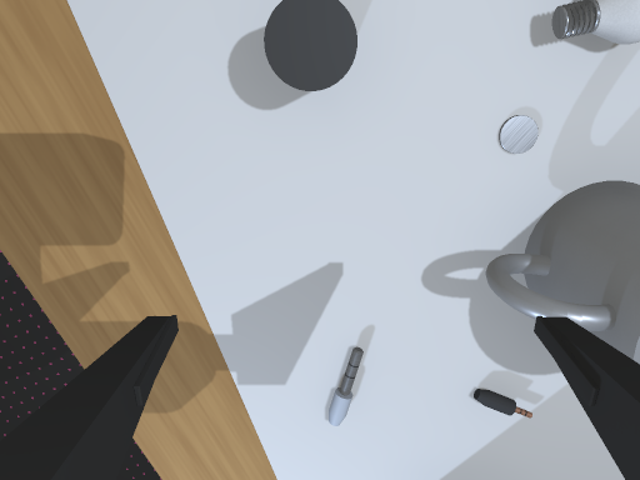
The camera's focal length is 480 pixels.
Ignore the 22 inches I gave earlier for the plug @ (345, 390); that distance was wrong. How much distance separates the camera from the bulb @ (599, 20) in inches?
Depth: 8 inches.
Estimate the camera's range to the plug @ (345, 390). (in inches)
It's roughly 10.9 inches from the lens.
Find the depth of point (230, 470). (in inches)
12.1 inches, roughly.
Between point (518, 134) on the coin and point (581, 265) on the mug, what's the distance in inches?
Estimated: 2.8 inches.
